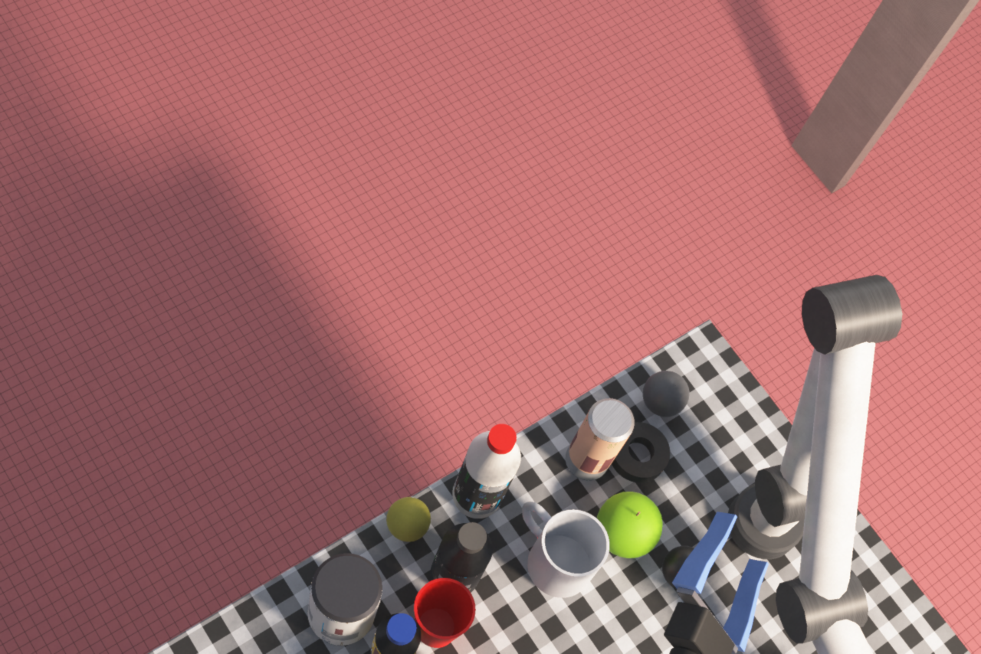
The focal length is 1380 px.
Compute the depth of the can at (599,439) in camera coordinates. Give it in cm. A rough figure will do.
About 153 centimeters.

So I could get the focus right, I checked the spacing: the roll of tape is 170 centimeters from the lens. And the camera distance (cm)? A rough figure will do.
170 centimeters.

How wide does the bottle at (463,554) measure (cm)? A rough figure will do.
About 6 centimeters.

